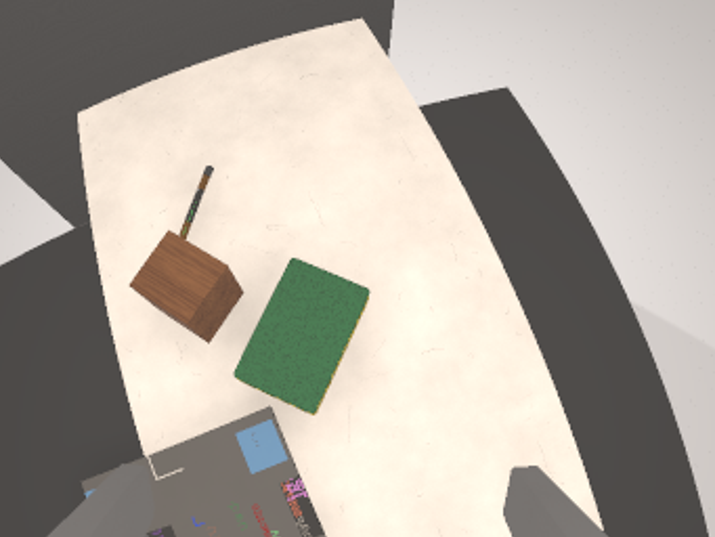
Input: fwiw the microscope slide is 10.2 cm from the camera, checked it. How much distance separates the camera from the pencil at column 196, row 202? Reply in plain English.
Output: It's roughly 44.7 cm from the lens.
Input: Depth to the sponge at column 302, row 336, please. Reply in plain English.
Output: 38.4 cm.
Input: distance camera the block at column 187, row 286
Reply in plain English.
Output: I'd estimate 35.3 cm.
